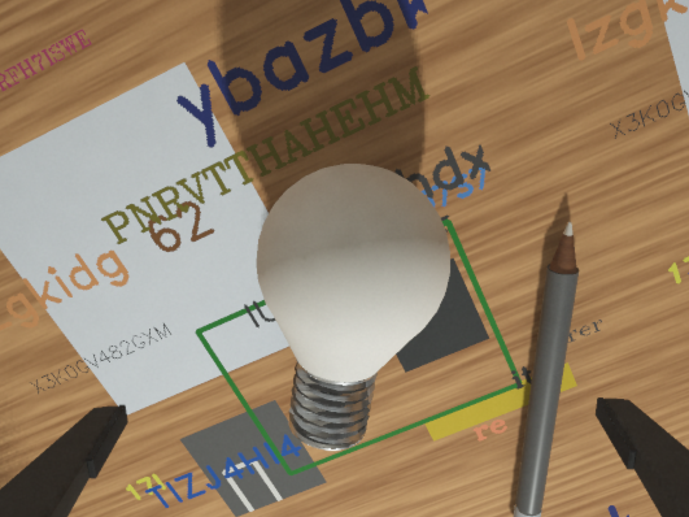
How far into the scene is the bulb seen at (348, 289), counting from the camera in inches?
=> 6.6 inches.
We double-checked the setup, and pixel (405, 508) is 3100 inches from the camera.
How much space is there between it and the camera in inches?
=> About 10.4 inches, going by the photo. Is 3100 inches a typo?
